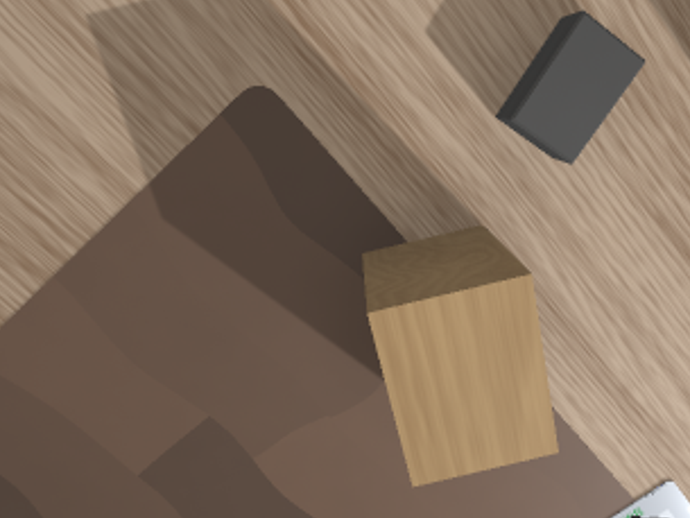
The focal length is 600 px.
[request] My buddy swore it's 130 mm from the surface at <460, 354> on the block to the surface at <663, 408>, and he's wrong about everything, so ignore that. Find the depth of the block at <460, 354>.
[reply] 195 mm
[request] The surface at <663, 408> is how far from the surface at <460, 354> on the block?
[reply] 156 mm
